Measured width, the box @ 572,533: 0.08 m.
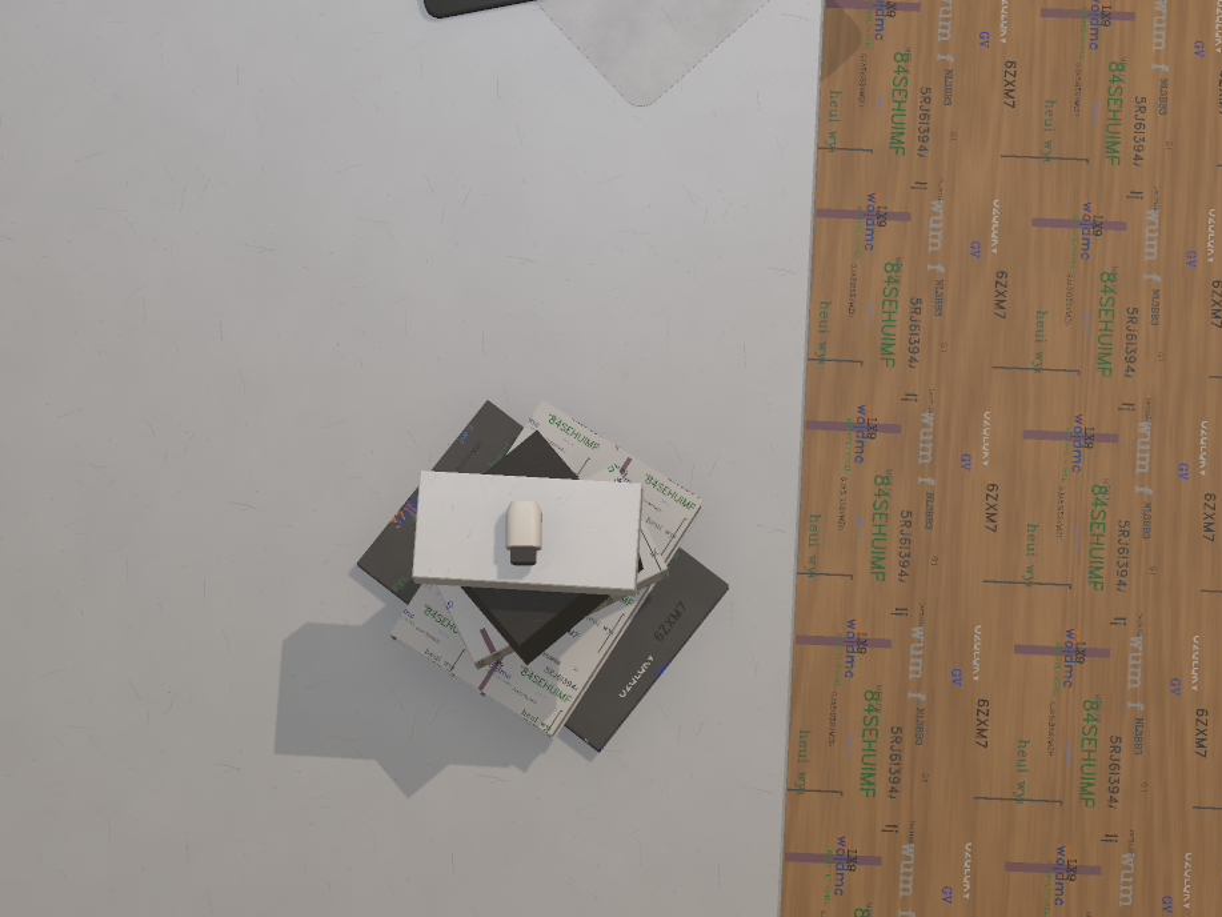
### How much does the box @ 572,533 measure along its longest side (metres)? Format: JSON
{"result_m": 0.16}

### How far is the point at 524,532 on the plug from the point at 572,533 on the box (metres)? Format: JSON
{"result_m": 0.04}

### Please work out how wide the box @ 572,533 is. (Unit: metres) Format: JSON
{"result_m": 0.08}

